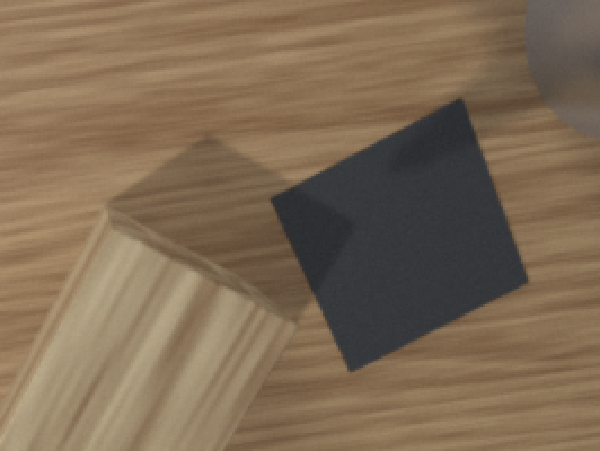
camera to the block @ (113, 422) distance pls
18.6 cm.
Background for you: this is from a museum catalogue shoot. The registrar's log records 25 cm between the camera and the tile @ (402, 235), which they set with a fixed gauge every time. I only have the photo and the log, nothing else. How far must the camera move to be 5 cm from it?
20 cm.
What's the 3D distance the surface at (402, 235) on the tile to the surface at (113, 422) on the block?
11.6 cm.
